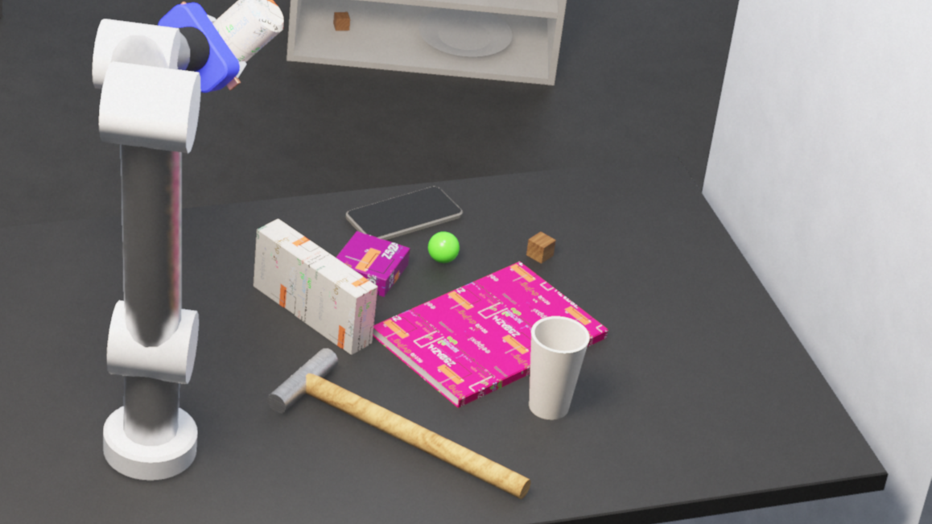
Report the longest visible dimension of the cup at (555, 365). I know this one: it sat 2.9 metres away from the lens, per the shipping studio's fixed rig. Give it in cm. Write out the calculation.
Distance ≈ 290.0 cm (as stated)
Edges: (557, 419), (560, 317)
Span in pixels = √((560 − 557)² + (419 − 317)²) = 102 px
Focal length ≈ 2470 px
Physical span = distance × span in pixels ÷ focal length = 290.0 × 102 ÷ 2470 = 12.0 cm
